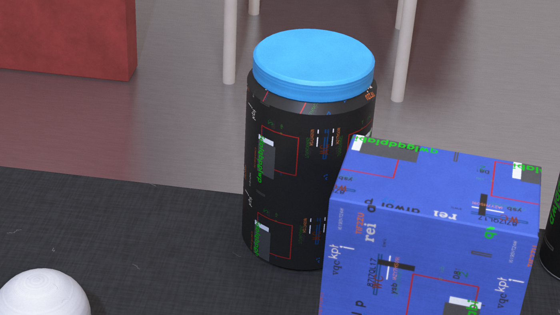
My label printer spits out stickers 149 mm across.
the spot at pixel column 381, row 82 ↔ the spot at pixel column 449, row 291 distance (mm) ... 1760
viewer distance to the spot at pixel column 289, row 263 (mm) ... 633
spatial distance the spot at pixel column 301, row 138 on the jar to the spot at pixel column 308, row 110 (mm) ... 20
